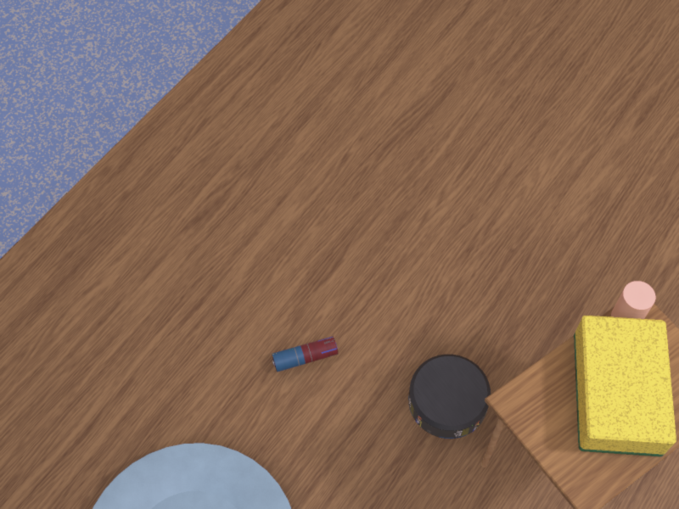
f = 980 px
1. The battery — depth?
approximately 106.1 cm
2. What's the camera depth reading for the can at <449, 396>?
approximately 102.1 cm
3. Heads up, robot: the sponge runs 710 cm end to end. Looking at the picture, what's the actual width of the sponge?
approximately 7.6 cm
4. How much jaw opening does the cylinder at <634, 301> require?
approximately 2.6 cm
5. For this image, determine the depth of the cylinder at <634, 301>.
approximately 83.6 cm
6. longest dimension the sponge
710 cm can't be right. It looks like about 11.4 cm.
